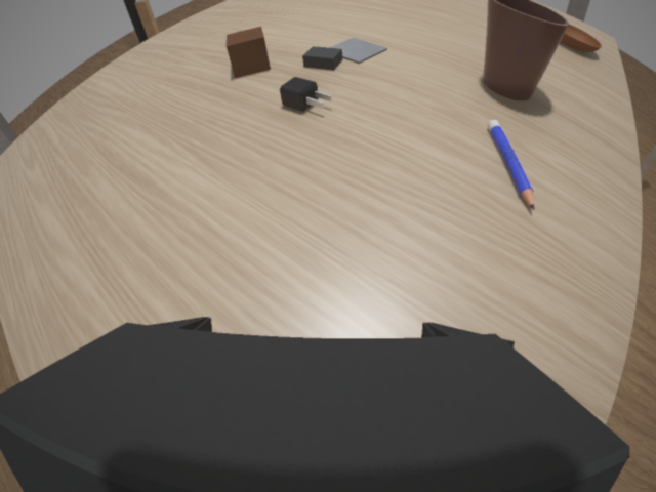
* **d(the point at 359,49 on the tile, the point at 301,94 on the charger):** 14.5 cm
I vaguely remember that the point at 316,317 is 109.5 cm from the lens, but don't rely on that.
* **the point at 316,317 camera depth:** 18 cm
